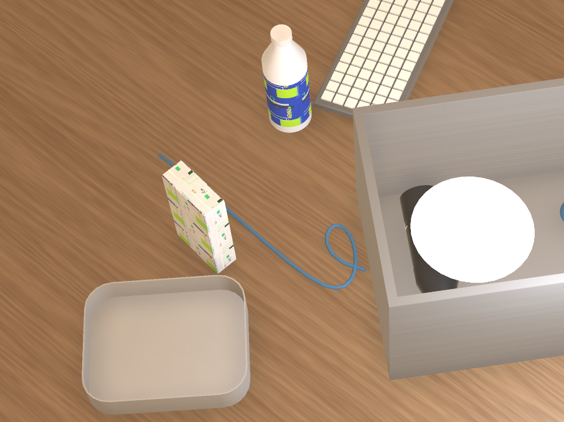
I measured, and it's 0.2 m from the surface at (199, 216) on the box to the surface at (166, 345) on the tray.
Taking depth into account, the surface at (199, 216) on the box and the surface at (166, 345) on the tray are 0.2 m apart.
